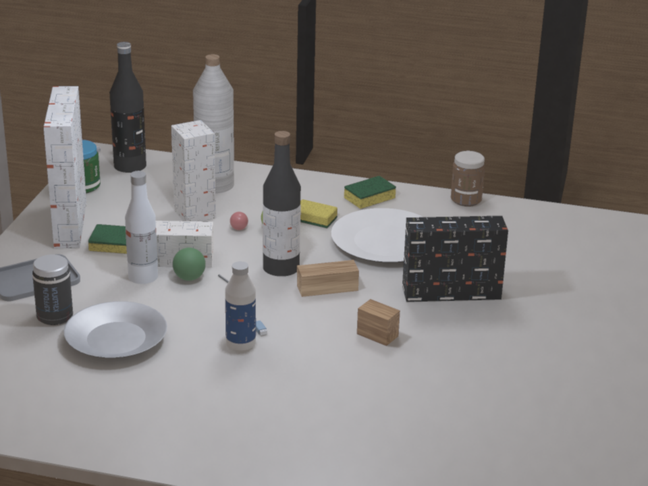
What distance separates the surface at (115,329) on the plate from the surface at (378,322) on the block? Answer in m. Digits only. 0.5
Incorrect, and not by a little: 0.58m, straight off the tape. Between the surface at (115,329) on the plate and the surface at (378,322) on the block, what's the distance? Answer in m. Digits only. 0.58
